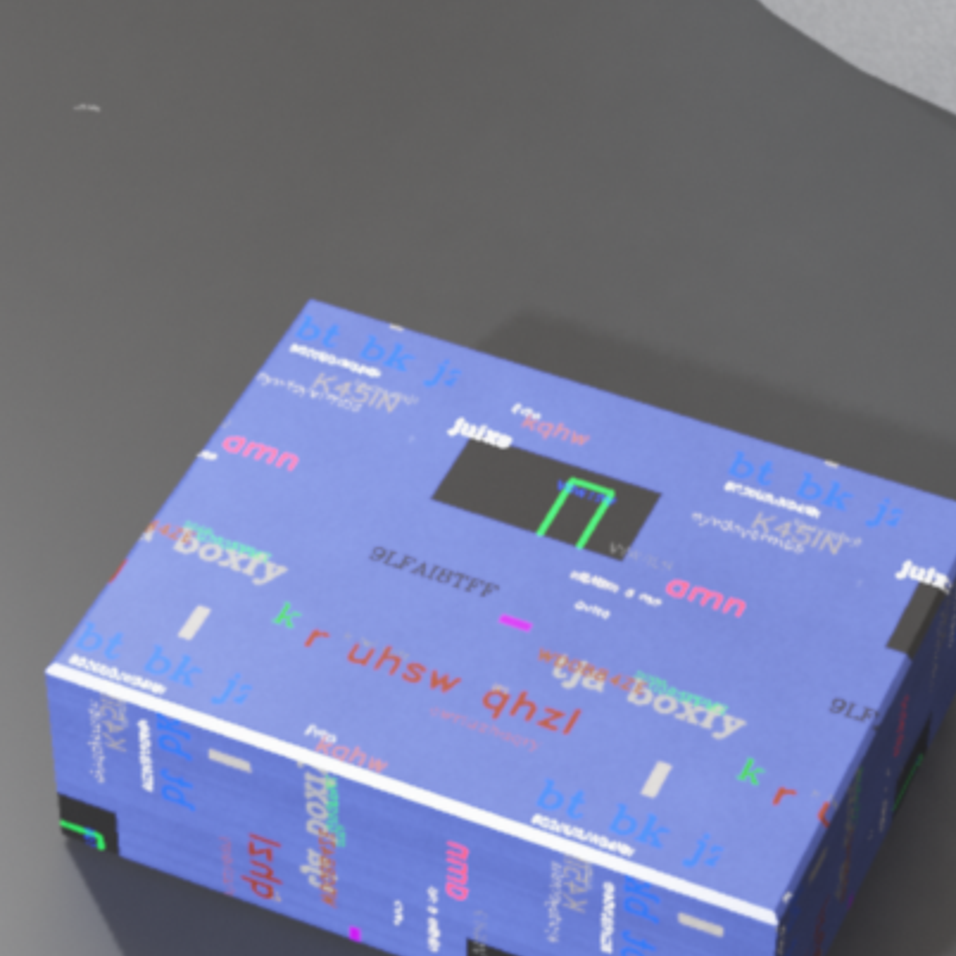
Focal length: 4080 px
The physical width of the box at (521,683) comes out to 9.1 cm.
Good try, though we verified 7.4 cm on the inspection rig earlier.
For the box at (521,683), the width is 7.4 cm.
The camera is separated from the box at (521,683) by 36.6 cm.
